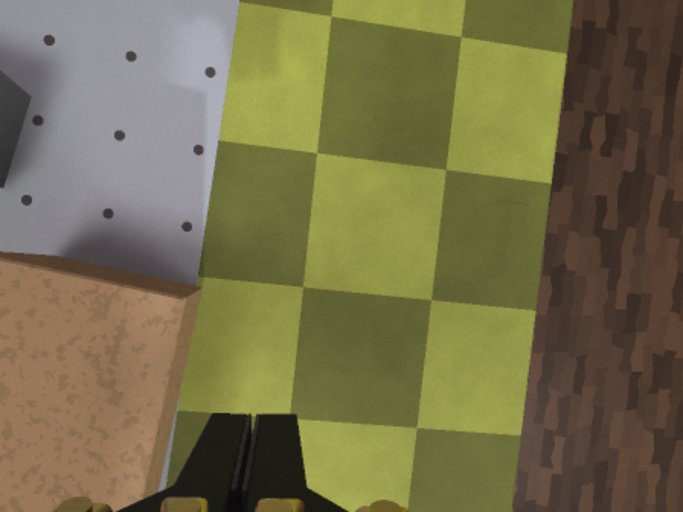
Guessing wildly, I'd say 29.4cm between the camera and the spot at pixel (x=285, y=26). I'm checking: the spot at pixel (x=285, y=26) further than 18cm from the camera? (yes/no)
yes

